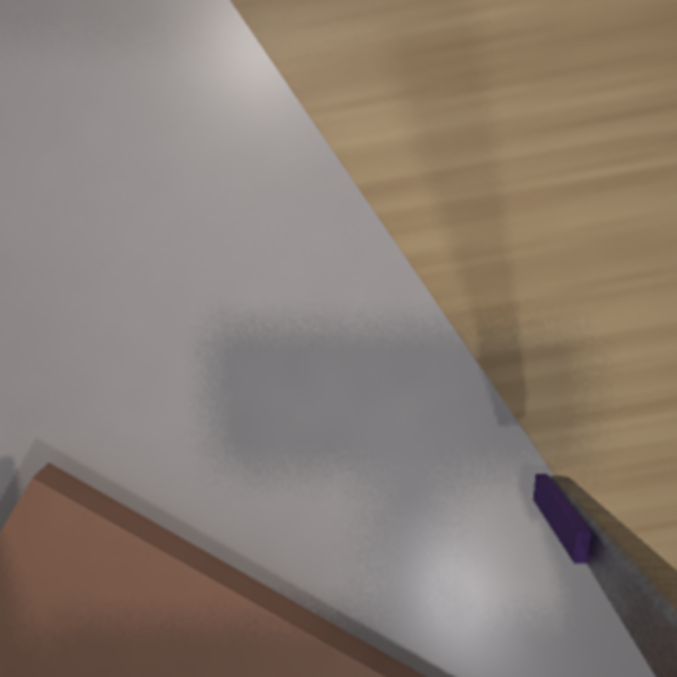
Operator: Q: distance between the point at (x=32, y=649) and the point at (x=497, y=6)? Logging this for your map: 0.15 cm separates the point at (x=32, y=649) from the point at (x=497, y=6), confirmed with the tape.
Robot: 0.15 cm can't be right. It looks like about 0.146 m.
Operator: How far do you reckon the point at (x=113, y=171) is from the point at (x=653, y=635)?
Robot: 0.104 m or so.
